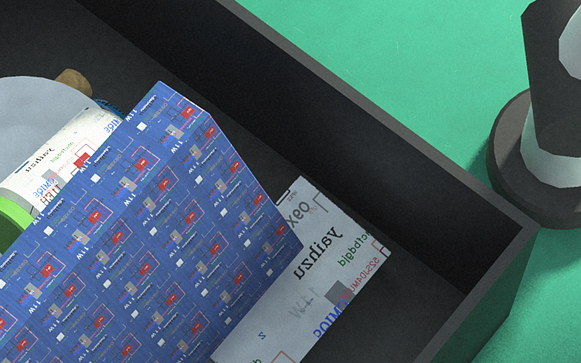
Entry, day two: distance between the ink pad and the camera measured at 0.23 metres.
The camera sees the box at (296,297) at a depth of 1.62 metres.
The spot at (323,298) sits 1.62 metres from the camera.
